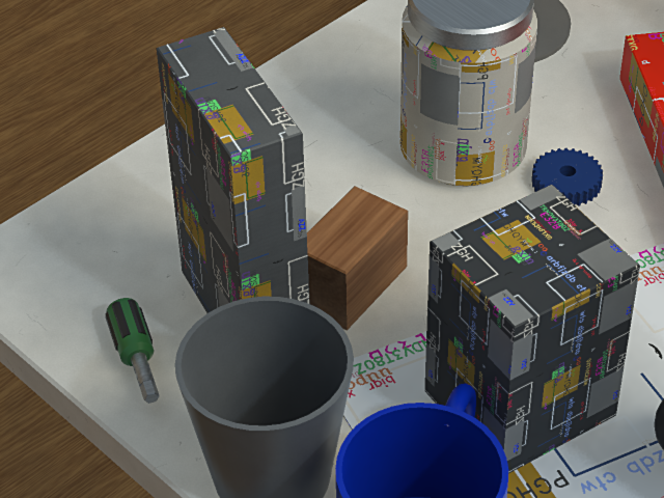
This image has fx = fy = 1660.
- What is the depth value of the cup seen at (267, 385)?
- I'd say 34 inches.
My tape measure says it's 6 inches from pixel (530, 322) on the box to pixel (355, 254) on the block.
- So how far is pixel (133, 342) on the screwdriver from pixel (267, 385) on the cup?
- 3 inches
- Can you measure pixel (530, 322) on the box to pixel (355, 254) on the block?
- 6 inches
